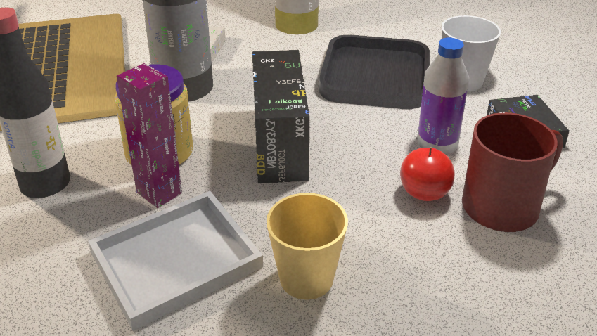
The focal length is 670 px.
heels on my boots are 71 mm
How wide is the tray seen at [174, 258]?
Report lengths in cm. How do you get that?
Depth ≈ 71.1 cm
Edge pixels: (109, 286), (236, 224)
Span in the image = √((236 - 109)² + (286 - 224)²) = 141 px
True span = depth · span in the image / focal length = 71.1 · 141 / 670 = 15.0 cm
